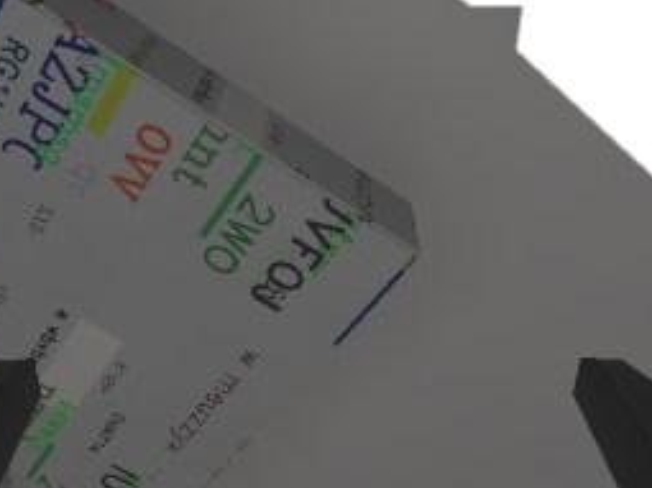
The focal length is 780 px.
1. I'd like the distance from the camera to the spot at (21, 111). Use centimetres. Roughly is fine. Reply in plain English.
The depth at the spot at (21, 111) is 17 centimetres.
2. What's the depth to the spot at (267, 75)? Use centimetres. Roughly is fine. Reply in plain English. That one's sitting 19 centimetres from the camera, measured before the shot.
Measured from the camera, the spot at (267, 75) is 19 centimetres away.
